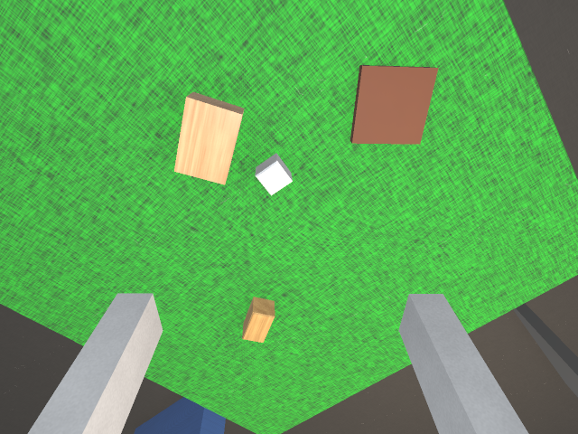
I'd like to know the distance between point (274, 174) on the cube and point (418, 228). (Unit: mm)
191
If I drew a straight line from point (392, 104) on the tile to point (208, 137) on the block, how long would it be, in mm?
172
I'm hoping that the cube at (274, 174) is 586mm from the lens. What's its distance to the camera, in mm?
300
